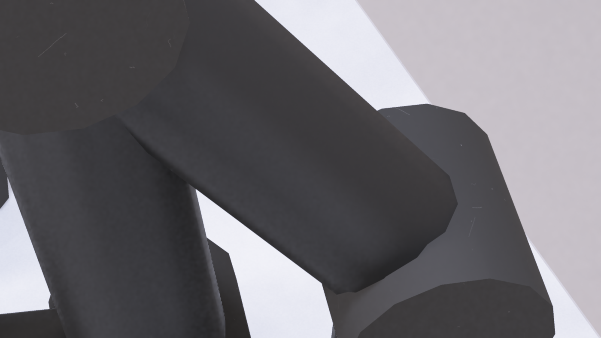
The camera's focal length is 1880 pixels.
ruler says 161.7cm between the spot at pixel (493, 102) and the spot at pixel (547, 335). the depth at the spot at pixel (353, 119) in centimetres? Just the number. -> 69.2
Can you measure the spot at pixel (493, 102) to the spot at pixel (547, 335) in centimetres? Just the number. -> 161.7
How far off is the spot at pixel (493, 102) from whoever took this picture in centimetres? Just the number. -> 236.3
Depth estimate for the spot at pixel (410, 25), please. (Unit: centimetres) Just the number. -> 244.8
